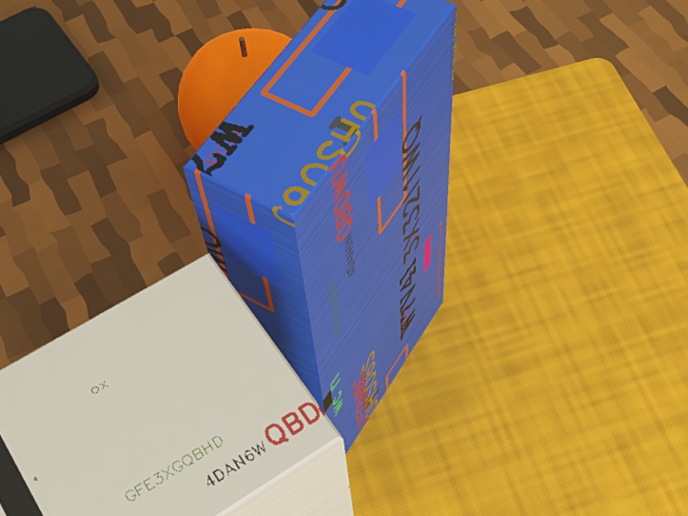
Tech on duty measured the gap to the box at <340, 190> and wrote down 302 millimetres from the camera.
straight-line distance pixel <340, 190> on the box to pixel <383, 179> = 31 millimetres
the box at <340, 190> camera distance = 302 millimetres
